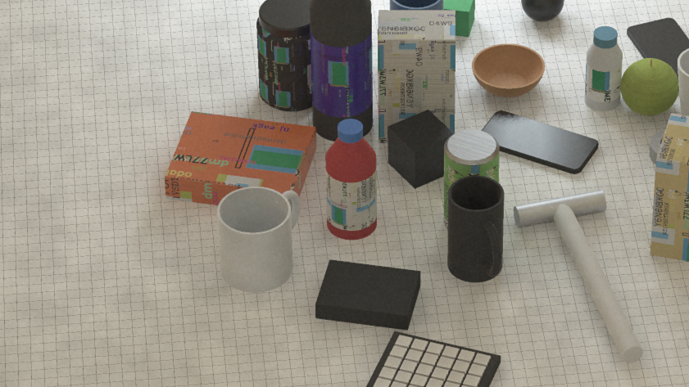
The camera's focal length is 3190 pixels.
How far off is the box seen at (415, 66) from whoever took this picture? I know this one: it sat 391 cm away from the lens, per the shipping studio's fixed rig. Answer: It's 391 cm away.
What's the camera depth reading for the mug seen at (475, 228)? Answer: 373 cm.
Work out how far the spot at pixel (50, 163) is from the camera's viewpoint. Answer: 397 cm.
